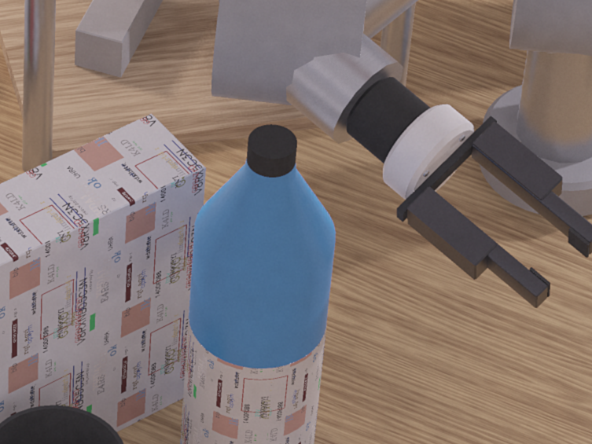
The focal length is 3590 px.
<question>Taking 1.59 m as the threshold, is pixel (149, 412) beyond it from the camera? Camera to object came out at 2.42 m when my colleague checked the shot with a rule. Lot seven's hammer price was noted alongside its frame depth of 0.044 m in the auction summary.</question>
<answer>yes</answer>
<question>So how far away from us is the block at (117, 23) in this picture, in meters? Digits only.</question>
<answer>2.62</answer>
